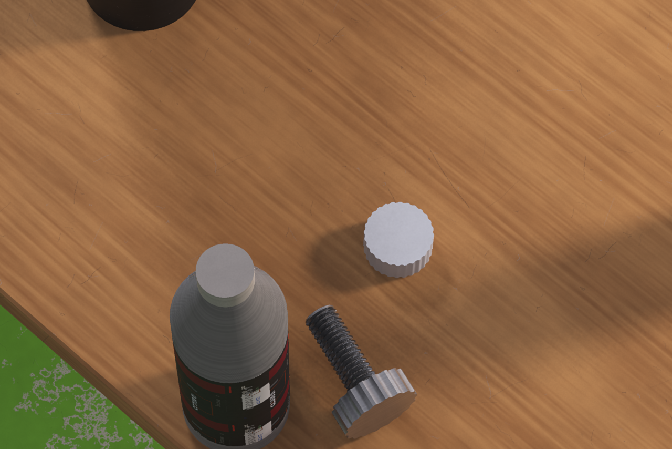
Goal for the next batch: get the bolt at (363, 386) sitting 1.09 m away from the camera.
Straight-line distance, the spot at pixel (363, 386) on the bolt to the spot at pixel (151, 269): 0.16 m.
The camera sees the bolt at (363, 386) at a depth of 1.37 m.
